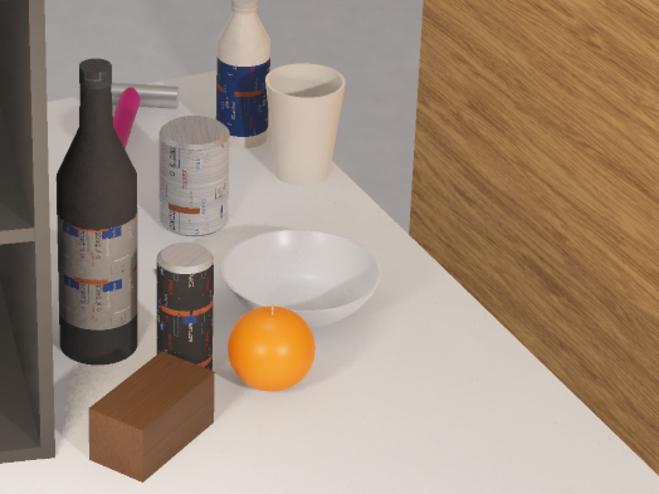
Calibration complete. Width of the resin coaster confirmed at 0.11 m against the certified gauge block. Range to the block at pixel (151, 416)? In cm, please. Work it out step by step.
True size ≈ 7.9 cm
Edge pixels: (123, 382), (180, 449)
Size in the image = √((180 − 123)² + (449 − 382)²) = 88 px
Focal length ≈ 2220 px
Distance = focal length × true size ÷ size in the image = 2220 × 7.9 ÷ 88 = 199.3 cm
